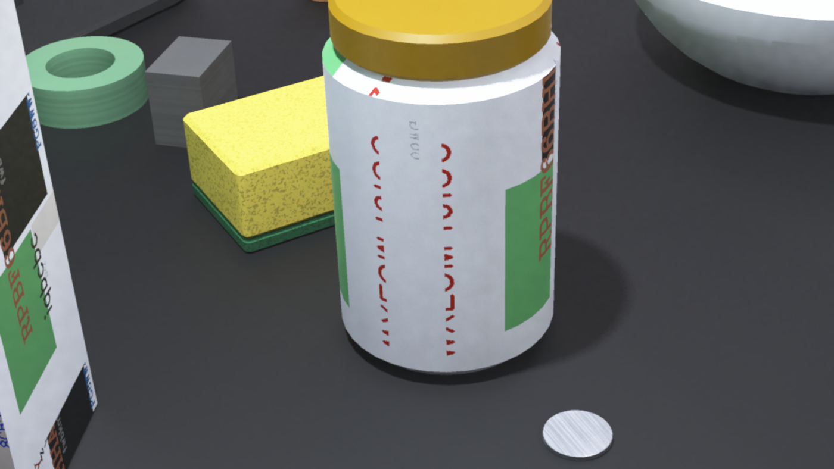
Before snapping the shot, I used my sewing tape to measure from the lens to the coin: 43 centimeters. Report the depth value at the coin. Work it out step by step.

Depth ≈ 43.0 cm (given)
Answer: 43.0 cm
